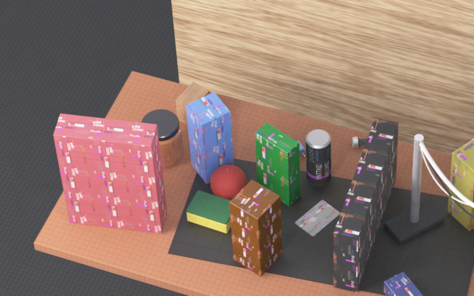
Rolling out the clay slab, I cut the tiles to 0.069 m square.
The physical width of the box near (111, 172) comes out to 0.21 m.
